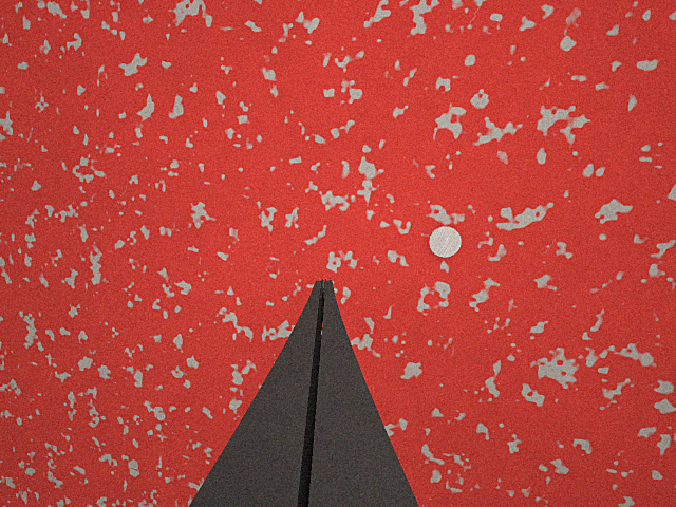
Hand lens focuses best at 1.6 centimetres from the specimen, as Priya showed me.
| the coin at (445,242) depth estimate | 17.2 centimetres. |
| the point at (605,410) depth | 17 centimetres. |
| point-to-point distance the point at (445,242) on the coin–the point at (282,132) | 12.3 centimetres. |
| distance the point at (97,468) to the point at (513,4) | 43.6 centimetres. |
